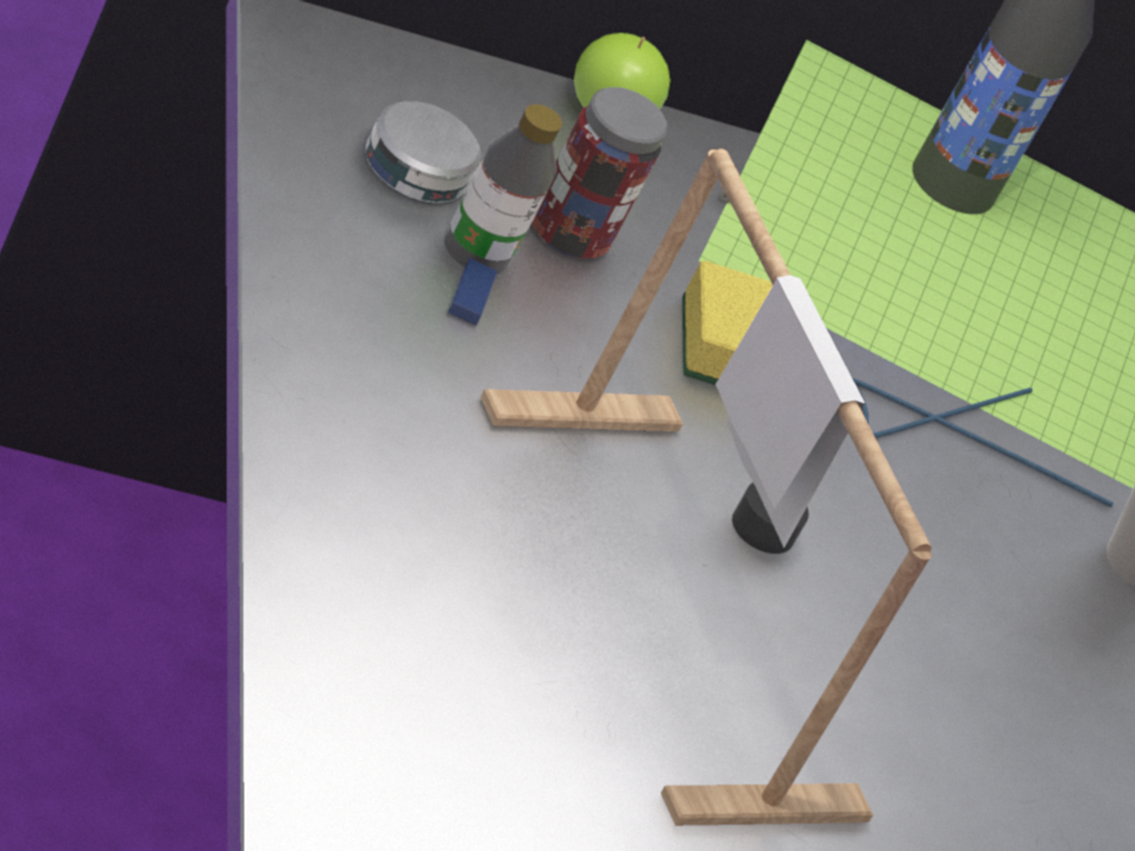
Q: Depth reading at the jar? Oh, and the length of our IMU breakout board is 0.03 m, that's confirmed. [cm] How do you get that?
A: Actual size ≈ 13.8 cm
Endpoints: (560, 252), (639, 94)
Apparent size = √((639 − 560)² + (252 − 94)²) = 177 px
Focal length ≈ 4990 px
Distance = focal length × actual size / apparent size = 4990 × 13.8 / 177 = 389.1 cm
